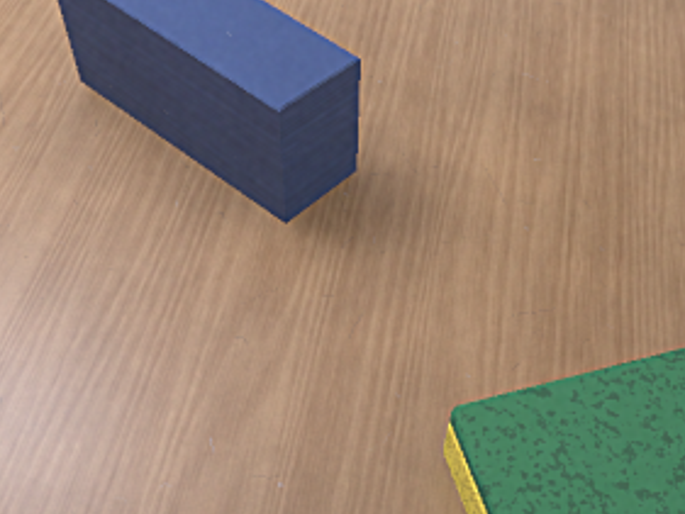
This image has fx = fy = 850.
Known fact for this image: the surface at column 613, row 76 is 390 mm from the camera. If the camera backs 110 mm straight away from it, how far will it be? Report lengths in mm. 500 mm
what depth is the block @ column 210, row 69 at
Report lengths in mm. 299 mm
